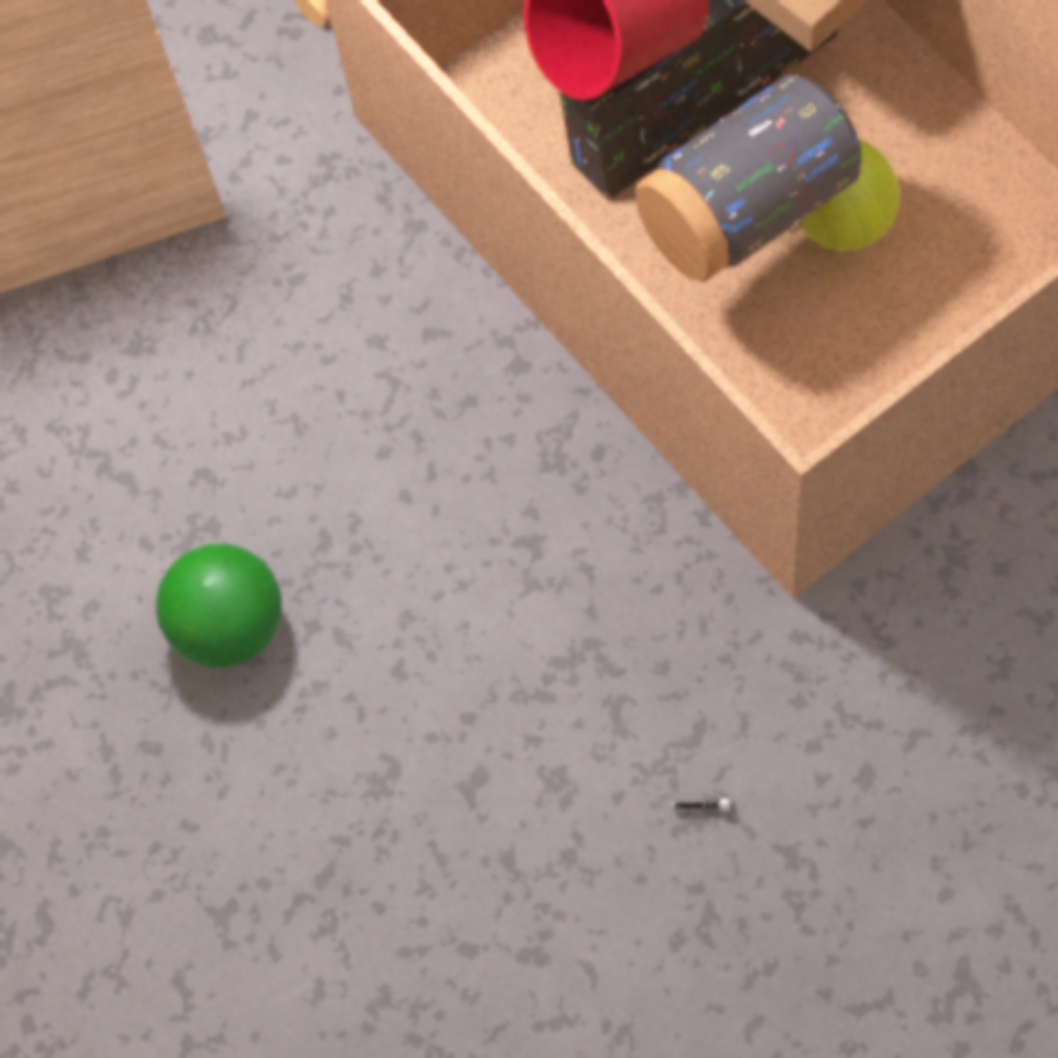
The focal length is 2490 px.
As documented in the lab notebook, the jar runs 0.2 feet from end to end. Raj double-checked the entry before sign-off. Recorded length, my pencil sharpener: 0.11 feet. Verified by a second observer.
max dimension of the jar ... 0.2 feet
